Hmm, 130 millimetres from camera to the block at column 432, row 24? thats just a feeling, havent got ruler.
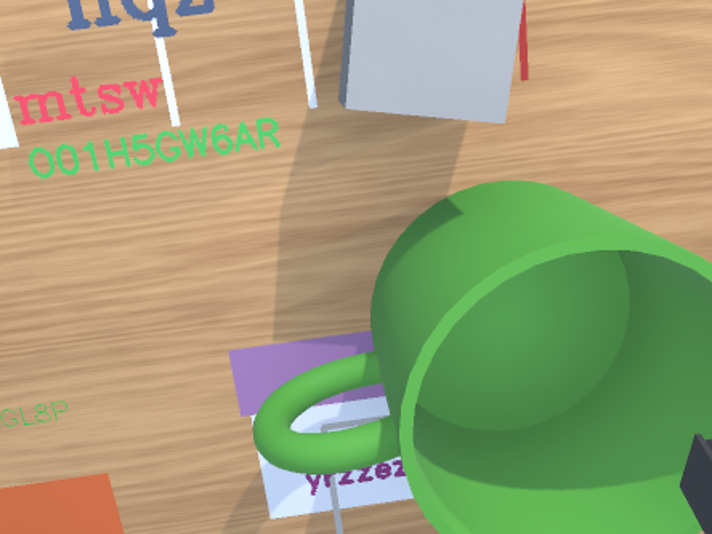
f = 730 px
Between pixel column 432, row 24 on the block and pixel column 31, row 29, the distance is 110 millimetres.
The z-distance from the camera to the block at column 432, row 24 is 172 millimetres.
